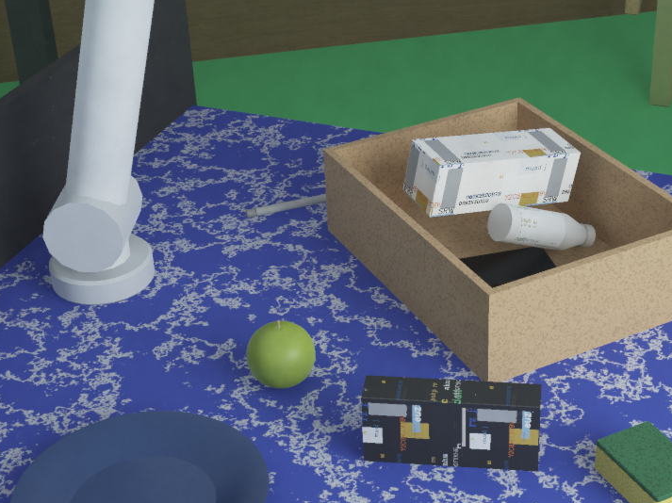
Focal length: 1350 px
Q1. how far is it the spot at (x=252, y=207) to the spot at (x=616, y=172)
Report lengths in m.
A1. 0.5 meters

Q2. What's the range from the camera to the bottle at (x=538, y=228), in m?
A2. 1.64 meters

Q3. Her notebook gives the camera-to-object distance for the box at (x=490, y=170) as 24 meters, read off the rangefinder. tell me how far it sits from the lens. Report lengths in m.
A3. 24 meters can't be right. It looks like about 1.62 meters.

